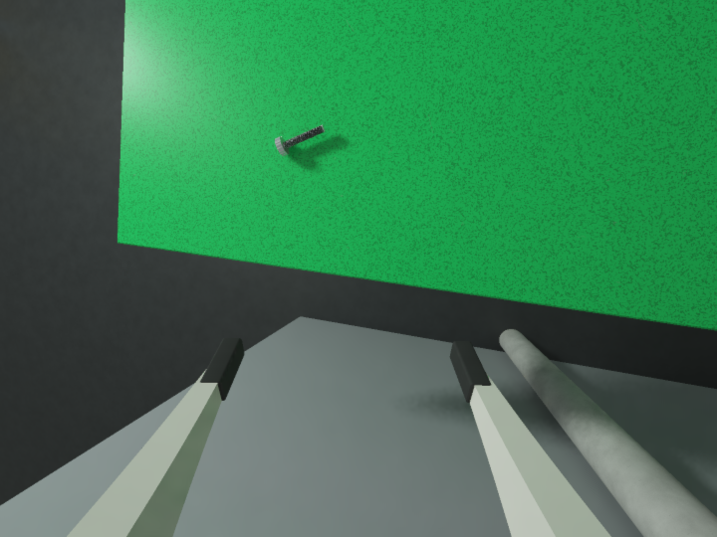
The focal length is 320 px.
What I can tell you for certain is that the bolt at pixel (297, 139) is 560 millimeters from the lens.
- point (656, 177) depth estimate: 479 millimeters
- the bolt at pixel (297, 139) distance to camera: 560 millimeters
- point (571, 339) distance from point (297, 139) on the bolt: 1708 millimeters
